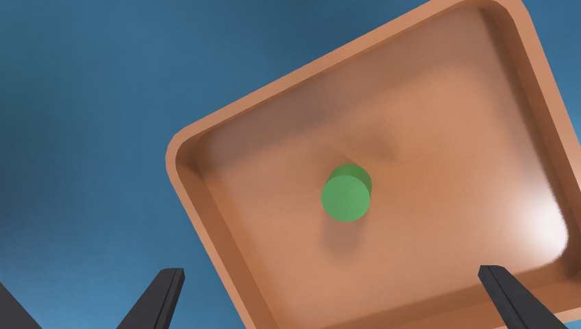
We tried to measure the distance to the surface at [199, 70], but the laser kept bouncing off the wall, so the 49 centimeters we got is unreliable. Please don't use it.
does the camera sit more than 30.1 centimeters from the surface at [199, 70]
no
